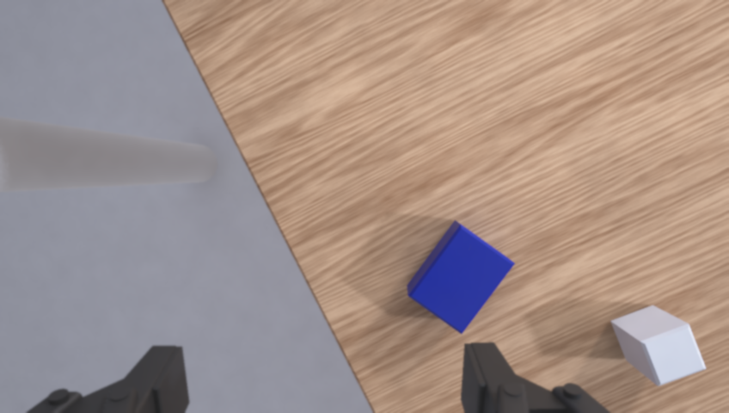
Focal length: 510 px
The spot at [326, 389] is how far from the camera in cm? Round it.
126
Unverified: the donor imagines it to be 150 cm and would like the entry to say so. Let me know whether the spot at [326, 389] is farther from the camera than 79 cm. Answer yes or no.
Yes.
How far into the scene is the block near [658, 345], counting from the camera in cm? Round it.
26
